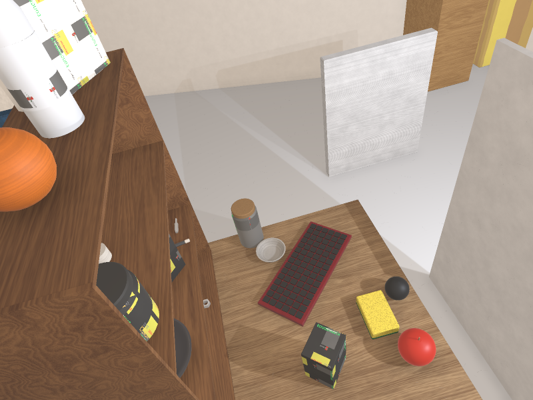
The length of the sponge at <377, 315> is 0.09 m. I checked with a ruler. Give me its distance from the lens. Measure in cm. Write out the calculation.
Physical size ~ 9.0 cm (as stated)
Edge pixels: (368, 293), (386, 335)
Size in pixels = sqrt((386 - 368)**2 + (335 - 293)**2) = 46 px
Focal length ~ 360 px
Depth = focal length * physical size / size in pixels = 360 * 9.0 / 46 = 70.4 cm
